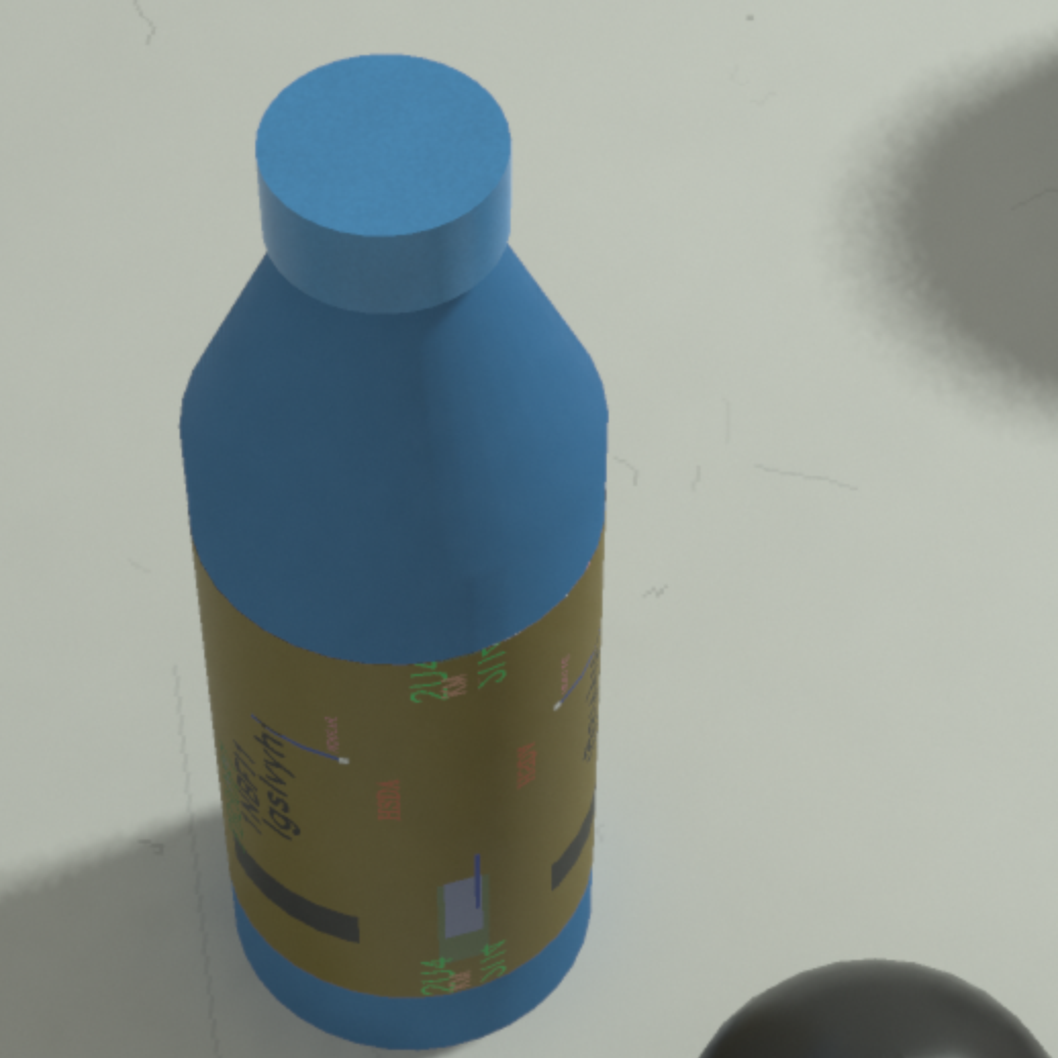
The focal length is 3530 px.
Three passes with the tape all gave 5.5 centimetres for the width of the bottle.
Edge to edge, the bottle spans 5.5 centimetres.
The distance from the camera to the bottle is 45.1 centimetres.
